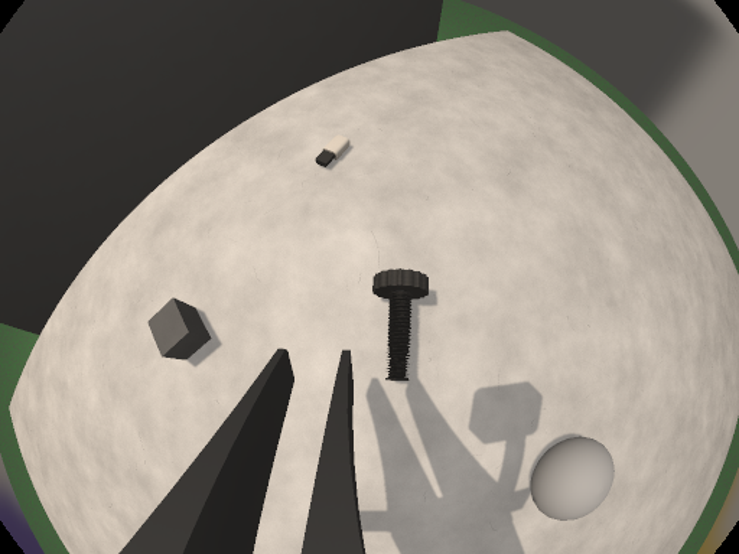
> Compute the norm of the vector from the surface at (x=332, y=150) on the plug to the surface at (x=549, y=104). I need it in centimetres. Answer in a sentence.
The straight-line distance between the surface at (x=332, y=150) on the plug and the surface at (x=549, y=104) is 35 centimeters.
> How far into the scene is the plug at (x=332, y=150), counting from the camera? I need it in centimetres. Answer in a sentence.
The camera is separated from the plug at (x=332, y=150) by 23.8 centimeters.
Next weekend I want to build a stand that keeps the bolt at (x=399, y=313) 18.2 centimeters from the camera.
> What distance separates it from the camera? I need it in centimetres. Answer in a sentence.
In camera coordinates, the bolt at (x=399, y=313) has a depth of 17.5 centimeters.
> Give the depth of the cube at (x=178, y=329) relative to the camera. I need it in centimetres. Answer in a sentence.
The cube at (x=178, y=329) has a depth from the camera of 16.3 centimeters.
